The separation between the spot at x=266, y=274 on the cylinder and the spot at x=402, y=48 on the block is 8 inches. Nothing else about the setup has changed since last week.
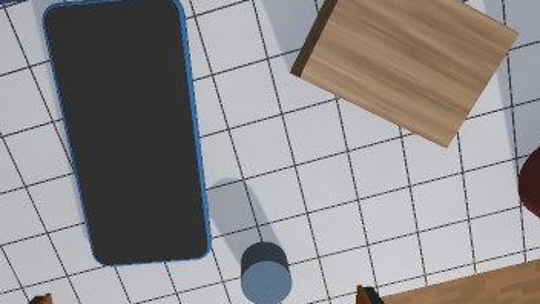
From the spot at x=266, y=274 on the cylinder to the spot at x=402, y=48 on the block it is 8 inches.
